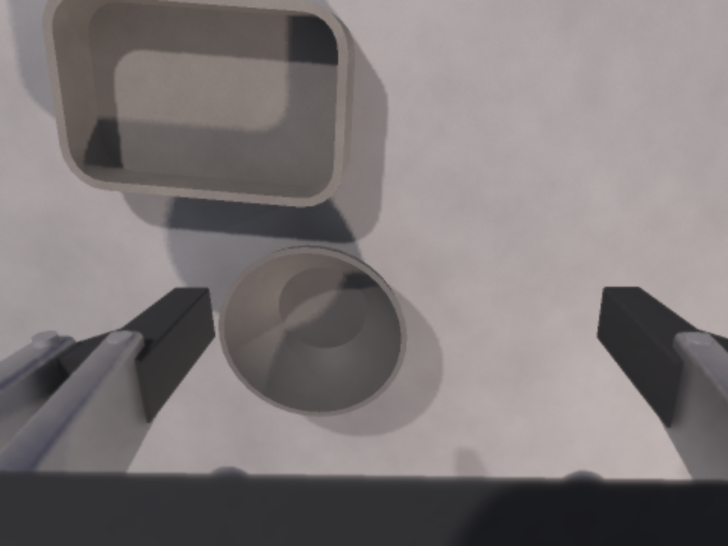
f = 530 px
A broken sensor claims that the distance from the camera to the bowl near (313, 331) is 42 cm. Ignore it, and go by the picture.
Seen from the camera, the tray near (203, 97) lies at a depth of 27 cm.
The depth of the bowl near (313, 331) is 31 cm.
